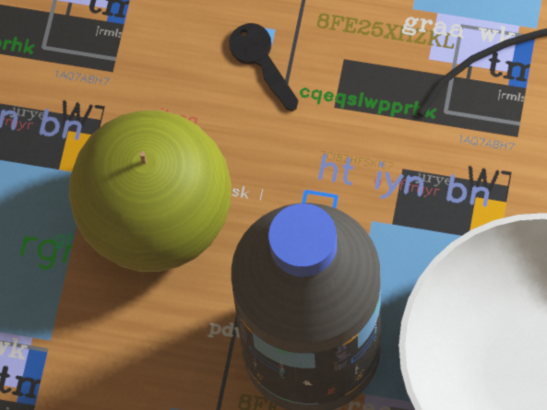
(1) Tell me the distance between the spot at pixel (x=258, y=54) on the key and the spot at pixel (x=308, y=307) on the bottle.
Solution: 0.22 meters
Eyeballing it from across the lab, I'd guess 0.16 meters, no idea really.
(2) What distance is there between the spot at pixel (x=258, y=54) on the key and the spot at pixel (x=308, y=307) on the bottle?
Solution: 0.22 meters
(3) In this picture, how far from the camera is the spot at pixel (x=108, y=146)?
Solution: 1.31 meters
